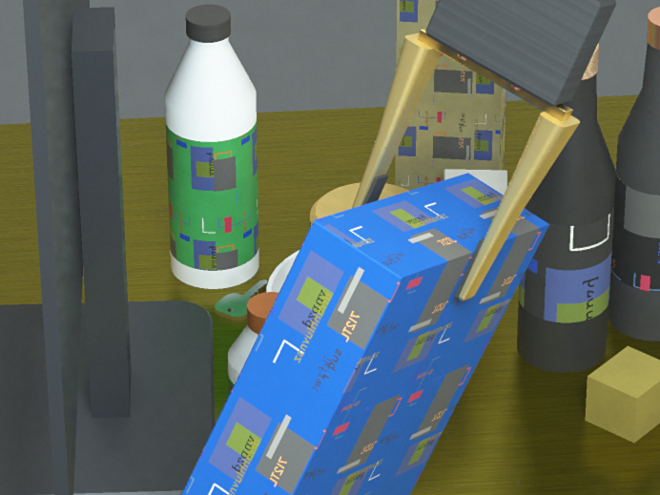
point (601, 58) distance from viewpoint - 4m.
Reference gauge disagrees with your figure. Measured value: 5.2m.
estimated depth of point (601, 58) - 5.2m.
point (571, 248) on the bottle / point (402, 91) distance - 0.5m.
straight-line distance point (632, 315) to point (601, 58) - 2.4m.
